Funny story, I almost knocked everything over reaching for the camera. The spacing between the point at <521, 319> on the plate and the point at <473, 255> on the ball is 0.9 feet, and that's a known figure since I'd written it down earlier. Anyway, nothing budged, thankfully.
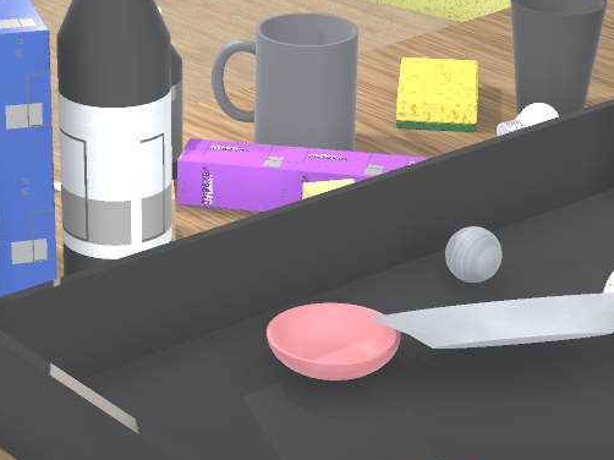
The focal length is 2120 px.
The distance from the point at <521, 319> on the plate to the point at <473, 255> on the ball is 0.9 feet.
